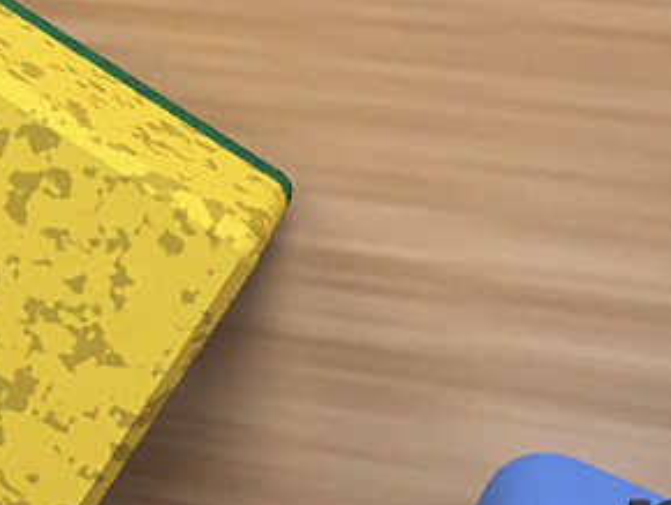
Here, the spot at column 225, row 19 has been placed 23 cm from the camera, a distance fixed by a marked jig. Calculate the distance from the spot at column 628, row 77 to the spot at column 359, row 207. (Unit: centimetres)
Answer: 5.2 centimetres
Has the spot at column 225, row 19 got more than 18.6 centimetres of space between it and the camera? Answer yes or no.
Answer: yes
